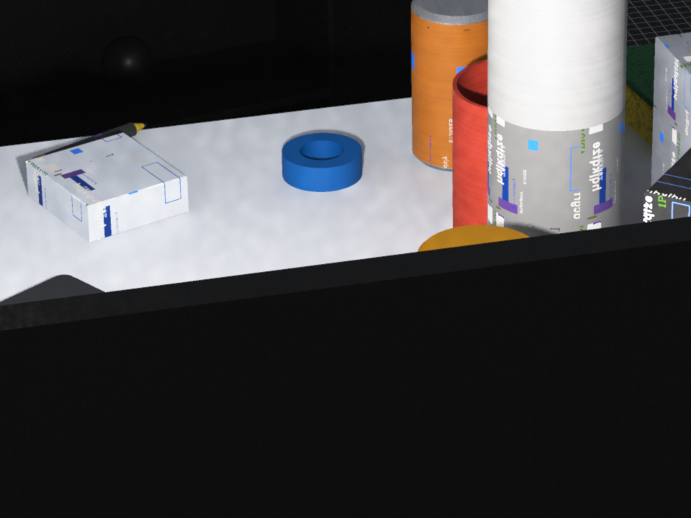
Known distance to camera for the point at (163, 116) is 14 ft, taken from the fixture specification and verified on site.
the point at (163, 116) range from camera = 14 ft
